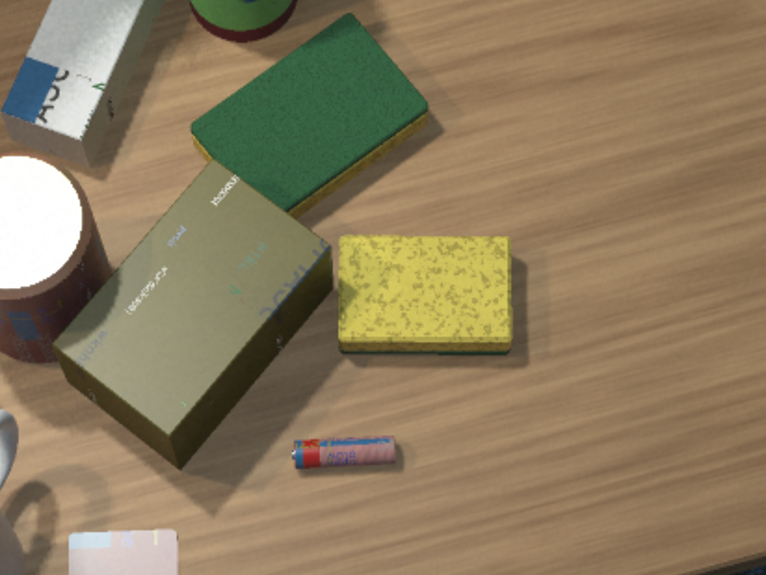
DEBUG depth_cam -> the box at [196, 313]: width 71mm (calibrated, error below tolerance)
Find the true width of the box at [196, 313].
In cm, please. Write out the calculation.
Real size = 7.1 cm, as given
Answer: 7.1 cm
